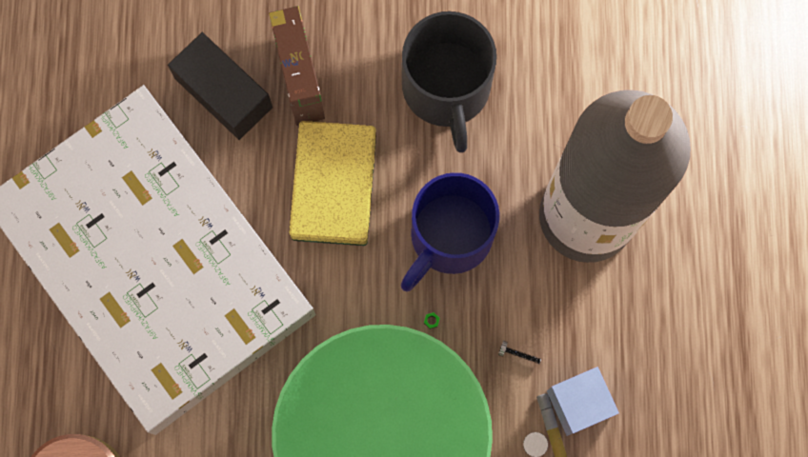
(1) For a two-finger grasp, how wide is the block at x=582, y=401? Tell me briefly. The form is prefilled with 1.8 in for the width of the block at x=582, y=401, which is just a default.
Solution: It's about 1.9 in across.
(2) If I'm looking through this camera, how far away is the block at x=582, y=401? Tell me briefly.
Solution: Close to 44.5 in.
